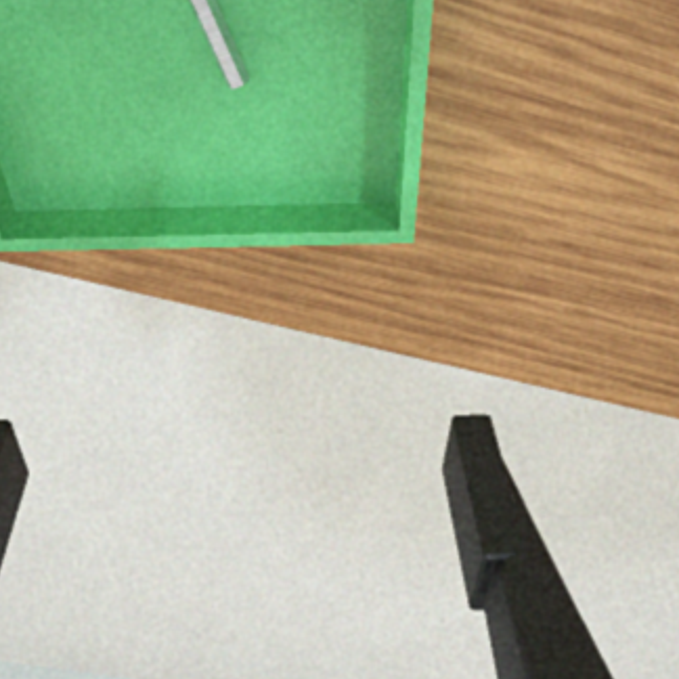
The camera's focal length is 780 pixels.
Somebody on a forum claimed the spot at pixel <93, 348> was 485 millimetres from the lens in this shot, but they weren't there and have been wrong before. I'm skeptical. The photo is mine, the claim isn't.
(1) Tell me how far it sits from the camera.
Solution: 370 millimetres
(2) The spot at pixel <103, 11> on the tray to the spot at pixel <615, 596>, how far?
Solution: 471 millimetres
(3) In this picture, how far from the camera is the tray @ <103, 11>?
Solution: 260 millimetres
